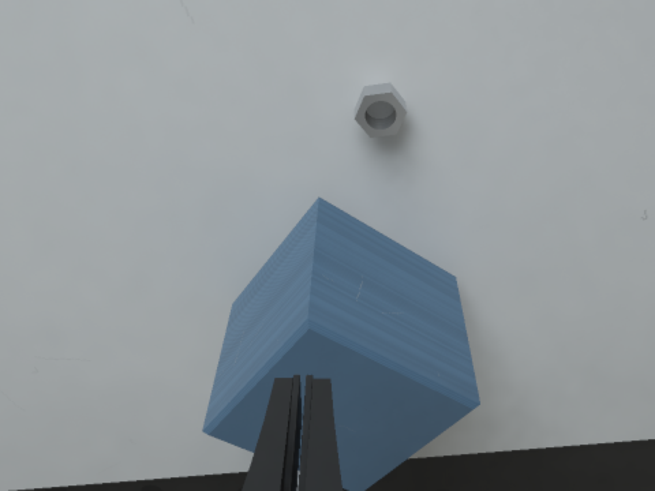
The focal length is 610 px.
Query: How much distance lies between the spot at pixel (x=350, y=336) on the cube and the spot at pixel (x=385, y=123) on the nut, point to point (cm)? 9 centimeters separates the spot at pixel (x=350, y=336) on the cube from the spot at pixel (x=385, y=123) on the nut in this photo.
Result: 9 centimeters
